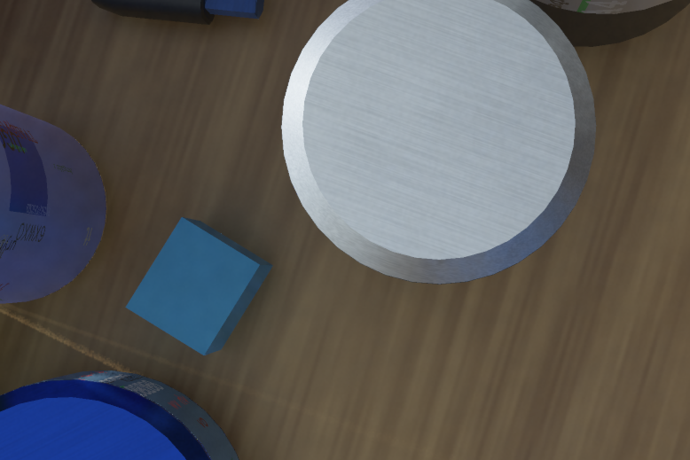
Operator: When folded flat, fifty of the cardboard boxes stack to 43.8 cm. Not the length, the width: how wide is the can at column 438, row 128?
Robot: around 5.2 cm
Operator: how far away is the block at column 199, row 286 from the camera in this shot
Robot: around 28.7 cm
